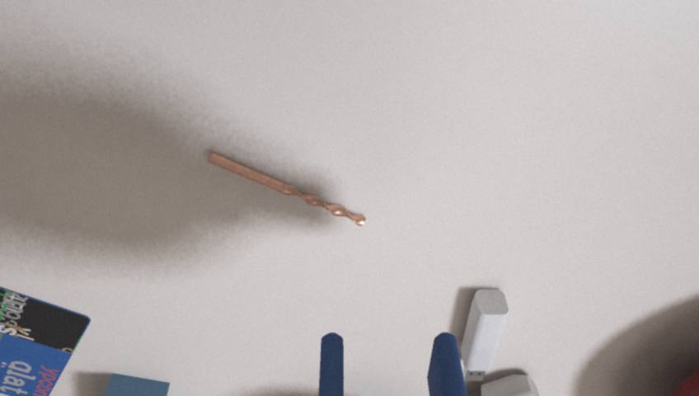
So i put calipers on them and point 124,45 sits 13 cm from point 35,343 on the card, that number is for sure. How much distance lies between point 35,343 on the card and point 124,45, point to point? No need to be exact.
13 cm
